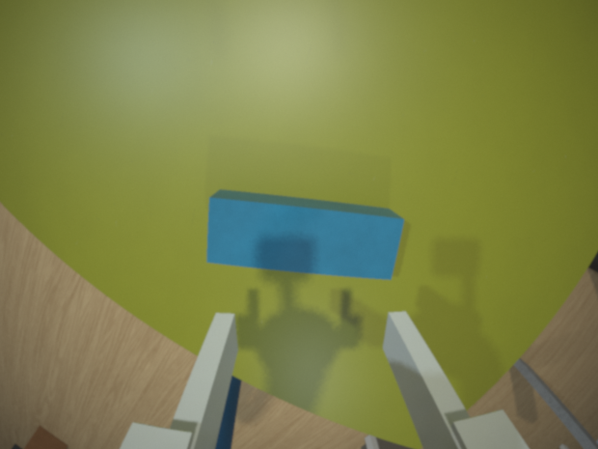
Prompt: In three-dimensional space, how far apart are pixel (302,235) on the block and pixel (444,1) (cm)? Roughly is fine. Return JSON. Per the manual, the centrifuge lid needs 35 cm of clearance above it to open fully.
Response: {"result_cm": 26}

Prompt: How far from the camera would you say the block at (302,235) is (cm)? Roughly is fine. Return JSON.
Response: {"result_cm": 24}

